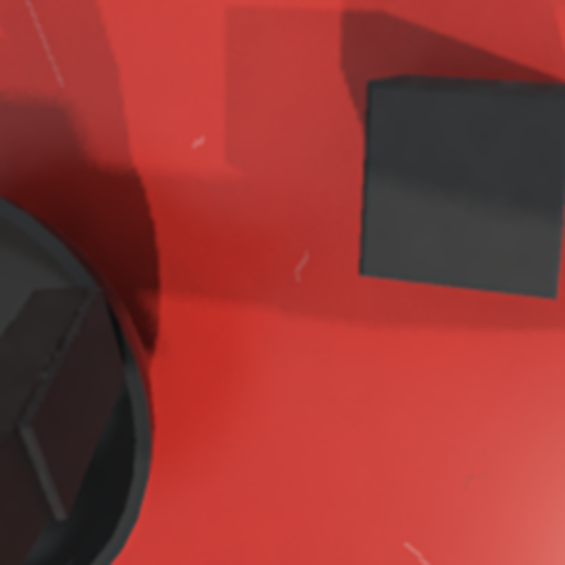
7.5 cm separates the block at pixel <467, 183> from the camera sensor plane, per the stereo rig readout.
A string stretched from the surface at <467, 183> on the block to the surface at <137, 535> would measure 8.7 cm.
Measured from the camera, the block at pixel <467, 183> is 7.5 cm away.
